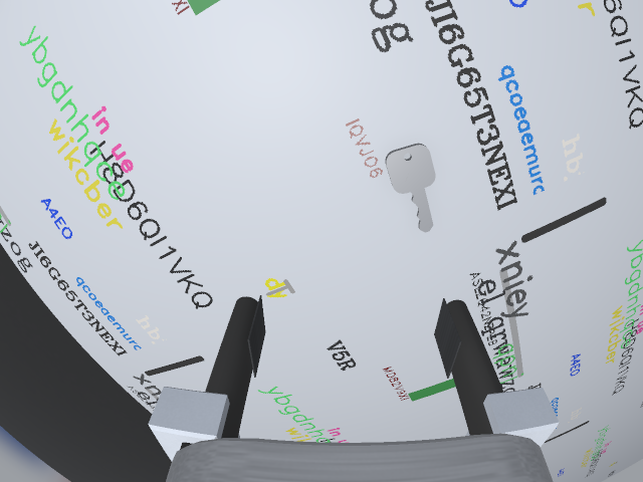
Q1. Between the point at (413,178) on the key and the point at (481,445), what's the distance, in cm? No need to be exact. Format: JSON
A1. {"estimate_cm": 14}

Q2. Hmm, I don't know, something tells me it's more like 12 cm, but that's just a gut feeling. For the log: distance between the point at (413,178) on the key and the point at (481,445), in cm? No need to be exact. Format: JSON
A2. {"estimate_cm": 14}

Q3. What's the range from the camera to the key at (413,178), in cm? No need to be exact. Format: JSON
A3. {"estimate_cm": 18}

